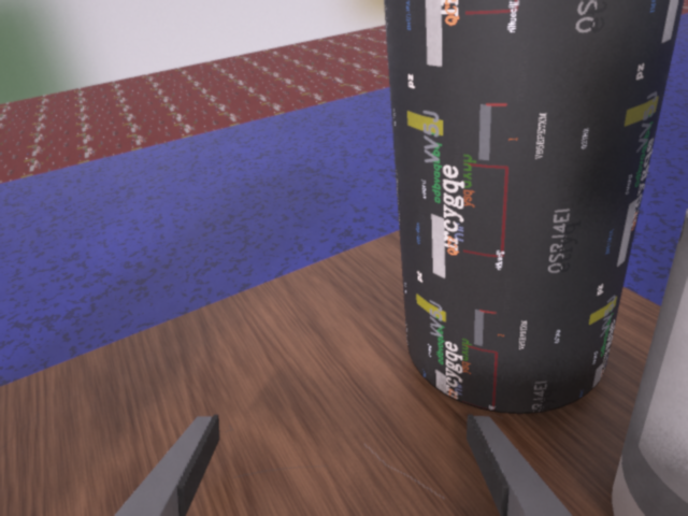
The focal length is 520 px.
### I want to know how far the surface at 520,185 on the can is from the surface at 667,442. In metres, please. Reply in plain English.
roughly 0.059 meters

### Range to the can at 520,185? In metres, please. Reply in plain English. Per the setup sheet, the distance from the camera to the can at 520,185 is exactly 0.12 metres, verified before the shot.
It's 0.12 meters away.

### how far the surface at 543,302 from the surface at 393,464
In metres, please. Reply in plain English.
It comes to 0.065 meters.

